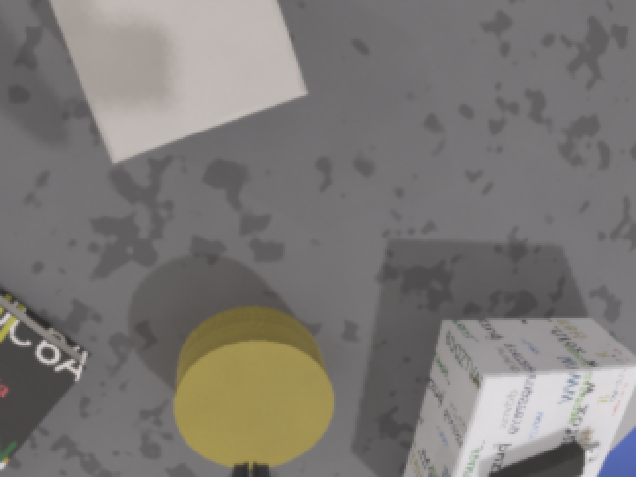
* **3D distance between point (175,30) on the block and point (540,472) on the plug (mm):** 157
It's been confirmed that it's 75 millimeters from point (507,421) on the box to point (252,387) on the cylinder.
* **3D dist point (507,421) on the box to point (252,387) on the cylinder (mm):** 75
